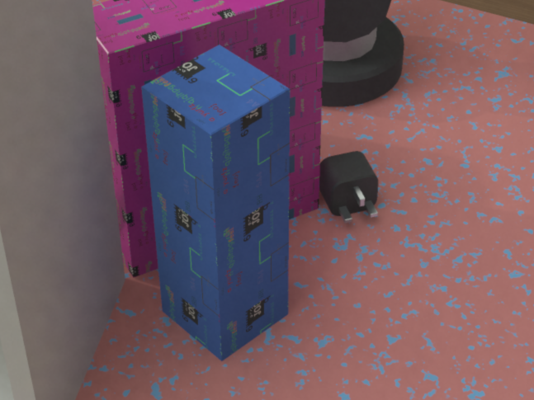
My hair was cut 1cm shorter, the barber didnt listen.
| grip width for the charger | 5cm |
